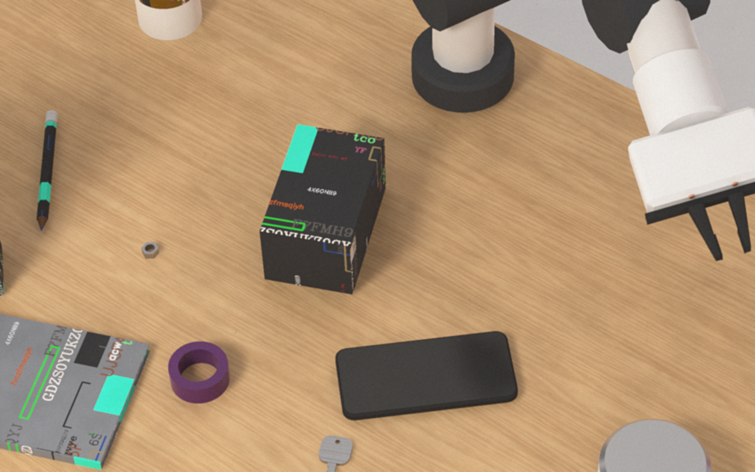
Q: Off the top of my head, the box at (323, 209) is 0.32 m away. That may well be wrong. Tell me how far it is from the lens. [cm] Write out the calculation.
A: Physical span ≈ 13.7 cm
Edges: (299, 285), (346, 132)
Span in the image = sqrt((346 - 299)^2 + (285 - 132)^2) = 160 px
Focal length ≈ 2060 px
Depth = focal length * physical span / span in the image = 2060 * 13.7 / 160 = 176.4 cm
